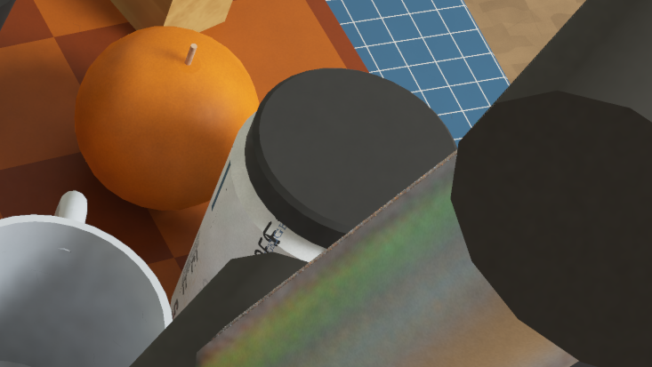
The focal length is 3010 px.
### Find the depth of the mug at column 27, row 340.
1114 mm.

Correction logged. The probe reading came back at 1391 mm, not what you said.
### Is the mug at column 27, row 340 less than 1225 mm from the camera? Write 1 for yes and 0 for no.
0

